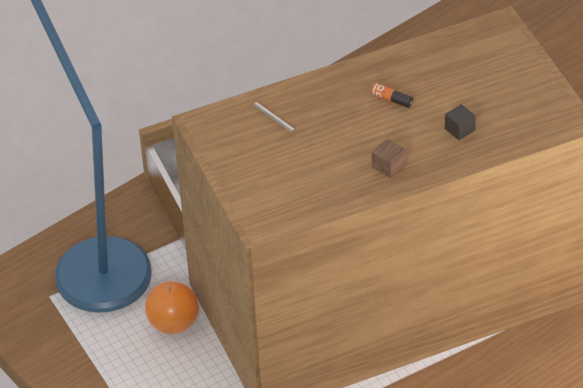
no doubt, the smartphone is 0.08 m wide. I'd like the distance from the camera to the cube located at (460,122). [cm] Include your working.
Actual size ≈ 3.7 cm
Opposite edges: (446, 130), (473, 114)
Size in pixels = √((473 − 446)² + (130 − 114)²) = 31 px
Focal length ≈ 2400 px
Distance = focal length × actual size ÷ size in pixels = 2400 × 3.7 ÷ 31 = 286.5 cm
